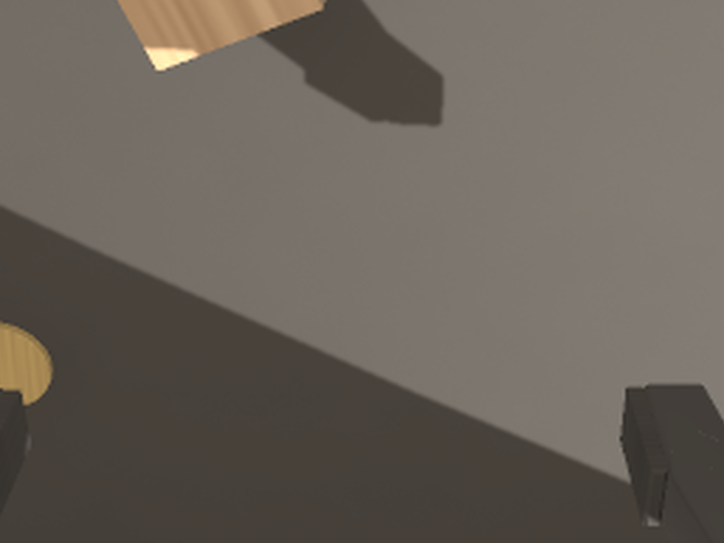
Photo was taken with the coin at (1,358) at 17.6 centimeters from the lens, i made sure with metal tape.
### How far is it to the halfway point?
8.8 centimeters

